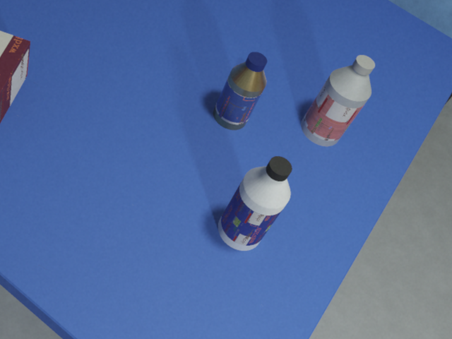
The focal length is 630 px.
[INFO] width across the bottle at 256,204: 6.2 cm
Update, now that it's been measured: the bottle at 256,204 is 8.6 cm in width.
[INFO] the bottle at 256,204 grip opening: 8.6 cm
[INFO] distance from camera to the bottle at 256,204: 110.4 cm
